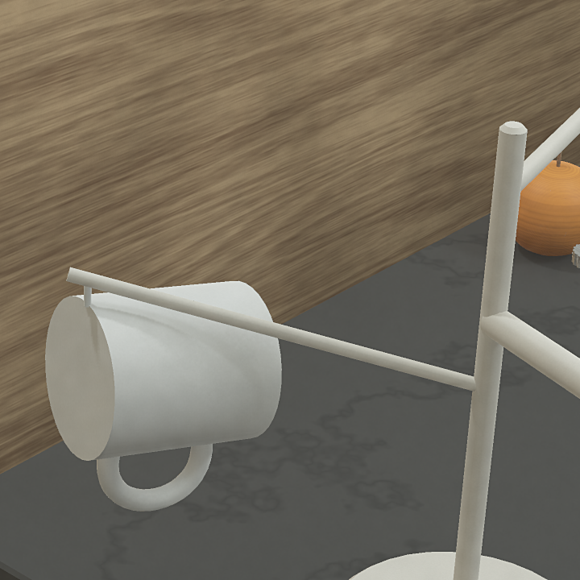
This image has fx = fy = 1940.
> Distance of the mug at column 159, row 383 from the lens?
0.808 m
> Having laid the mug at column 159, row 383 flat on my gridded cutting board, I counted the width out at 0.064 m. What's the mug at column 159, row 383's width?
0.064 m
